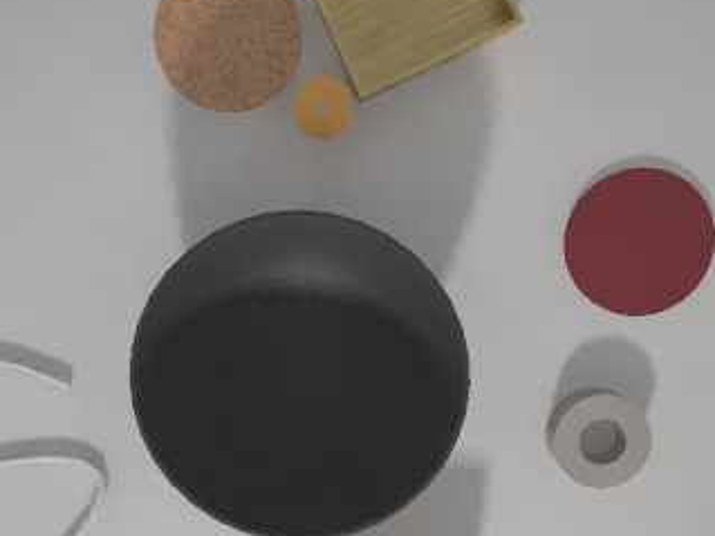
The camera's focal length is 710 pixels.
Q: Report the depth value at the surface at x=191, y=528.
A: roughly 50.1 cm
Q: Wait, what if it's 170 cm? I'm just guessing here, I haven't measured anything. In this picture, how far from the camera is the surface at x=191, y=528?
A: roughly 50.1 cm
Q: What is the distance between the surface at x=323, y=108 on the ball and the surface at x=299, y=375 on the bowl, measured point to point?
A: roughly 18 cm
